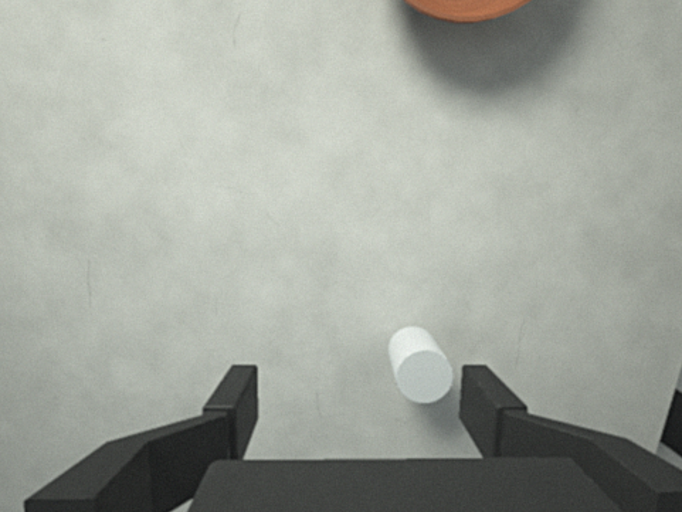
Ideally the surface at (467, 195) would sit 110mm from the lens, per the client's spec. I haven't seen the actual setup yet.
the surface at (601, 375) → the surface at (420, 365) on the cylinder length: 184mm
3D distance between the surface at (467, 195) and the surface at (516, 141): 58mm
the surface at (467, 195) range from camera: 275mm
